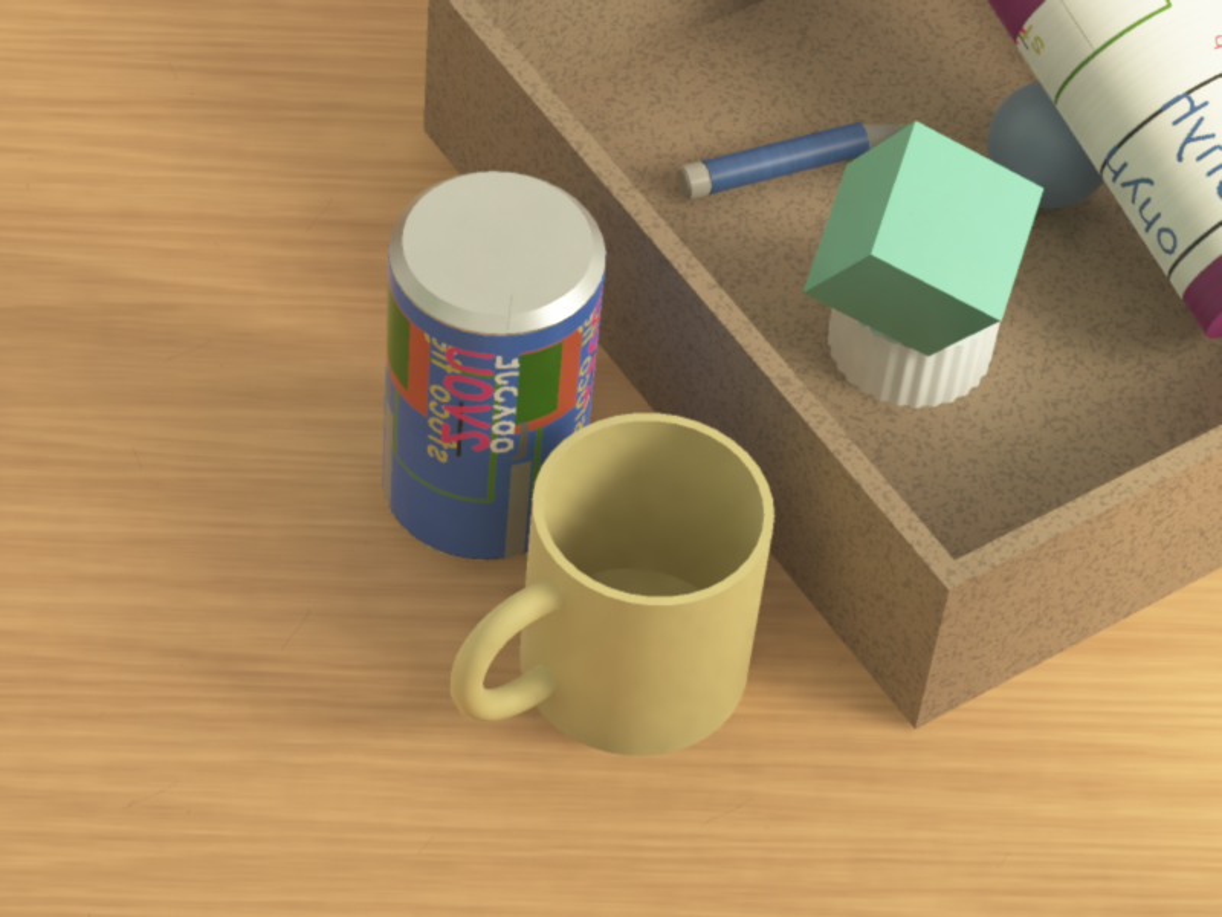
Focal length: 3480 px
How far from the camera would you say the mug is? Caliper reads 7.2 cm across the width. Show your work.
True size = 7.2 cm (given)
Endpoints: (528, 556), (757, 612)
Apparent size = sqrt((757 - 528)**2 + (612 - 556)**2) = 236 px
Depth = focal length * true size / apparent size = 3480 * 7.2 / 236 = 106.2 cm
